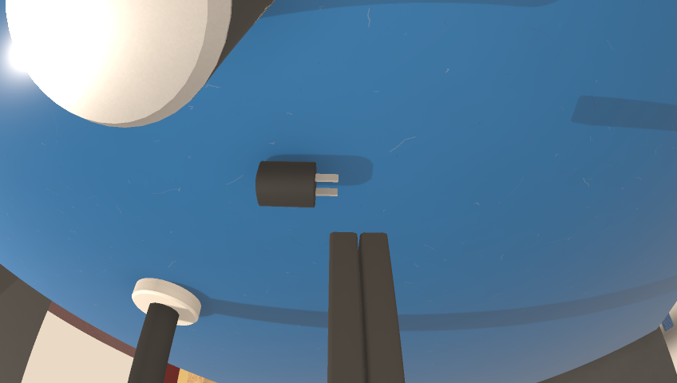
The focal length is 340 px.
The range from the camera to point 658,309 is 51 cm.
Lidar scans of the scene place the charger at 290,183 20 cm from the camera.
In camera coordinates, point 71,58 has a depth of 6 cm.
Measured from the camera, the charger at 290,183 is 20 cm away.
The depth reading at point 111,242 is 29 cm.
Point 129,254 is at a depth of 30 cm.
